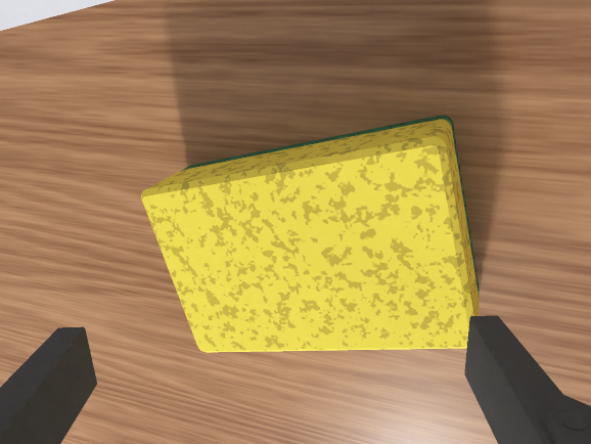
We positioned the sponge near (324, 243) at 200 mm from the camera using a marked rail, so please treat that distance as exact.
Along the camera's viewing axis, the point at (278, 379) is 297 mm out.
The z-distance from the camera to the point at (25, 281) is 342 mm.
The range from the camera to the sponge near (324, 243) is 200 mm.
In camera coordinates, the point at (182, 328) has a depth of 308 mm.
